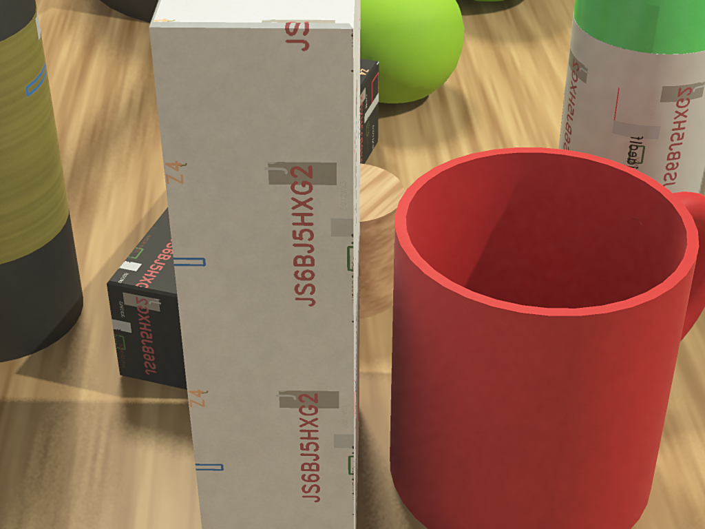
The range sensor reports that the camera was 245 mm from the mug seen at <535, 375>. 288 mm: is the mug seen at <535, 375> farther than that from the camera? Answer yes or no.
No.

